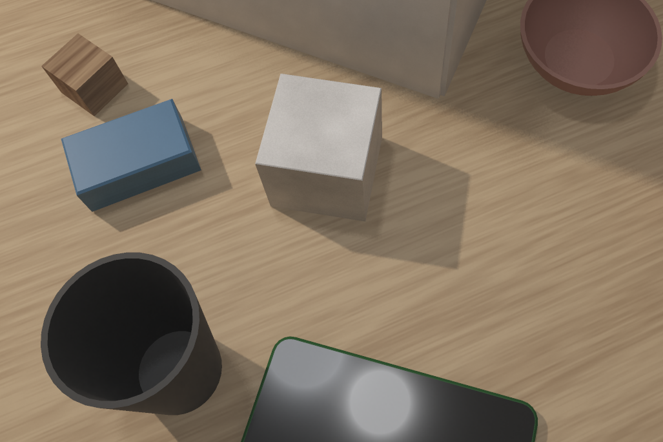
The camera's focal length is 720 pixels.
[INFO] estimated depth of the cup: 15.8 in
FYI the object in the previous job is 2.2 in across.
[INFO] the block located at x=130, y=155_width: 1.9 in
